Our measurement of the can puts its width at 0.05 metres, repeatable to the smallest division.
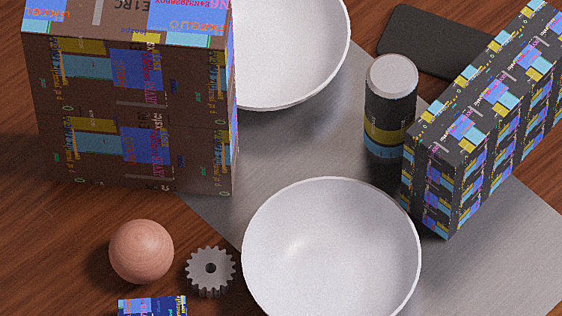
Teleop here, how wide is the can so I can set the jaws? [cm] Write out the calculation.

True span ≈ 5.0 cm (your figure)
No estimate is needed, so the answer is 5.0 cm.
